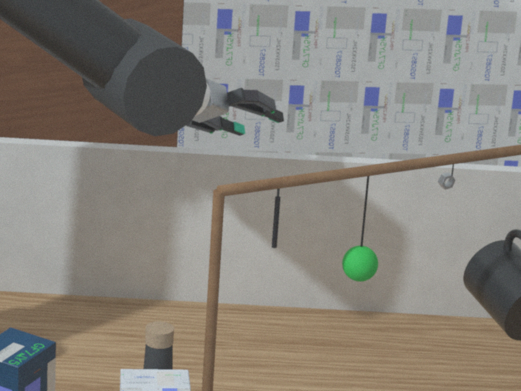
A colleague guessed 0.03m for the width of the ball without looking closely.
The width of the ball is 0.04m.
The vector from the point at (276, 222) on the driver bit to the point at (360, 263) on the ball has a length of 0.12m.
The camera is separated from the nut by 1.8m.
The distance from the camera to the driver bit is 1.71m.
